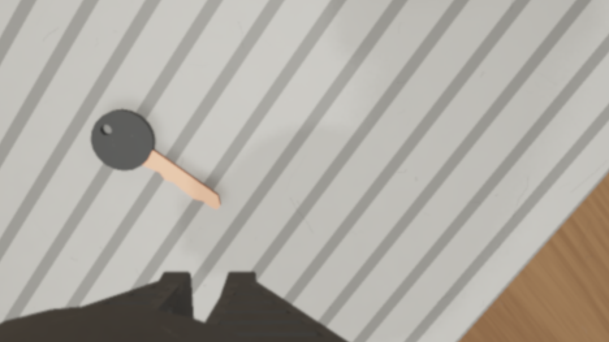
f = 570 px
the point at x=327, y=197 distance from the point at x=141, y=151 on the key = 7 centimetres.
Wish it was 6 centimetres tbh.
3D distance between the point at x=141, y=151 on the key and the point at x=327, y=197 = 7 centimetres.
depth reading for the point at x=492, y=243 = 22 centimetres.
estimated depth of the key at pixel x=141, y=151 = 21 centimetres.
